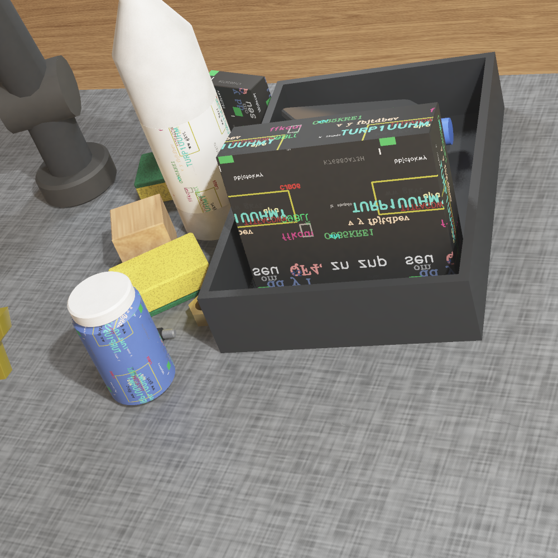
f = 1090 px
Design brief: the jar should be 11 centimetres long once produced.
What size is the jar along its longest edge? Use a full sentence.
The span of the jar along its longest direction is 13 centimetres.
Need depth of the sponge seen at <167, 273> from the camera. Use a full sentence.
The distance between the lens and the sponge seen at <167, 273> is 115 centimetres.
